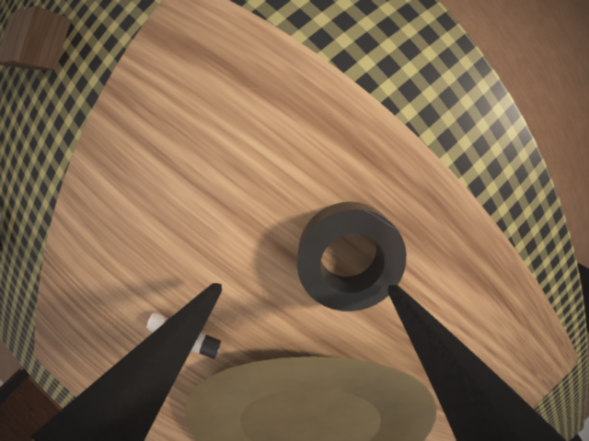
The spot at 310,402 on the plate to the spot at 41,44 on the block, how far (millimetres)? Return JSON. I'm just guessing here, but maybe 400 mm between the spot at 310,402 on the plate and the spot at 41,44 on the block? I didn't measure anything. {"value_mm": 326}
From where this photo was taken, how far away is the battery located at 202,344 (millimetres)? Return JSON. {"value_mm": 161}
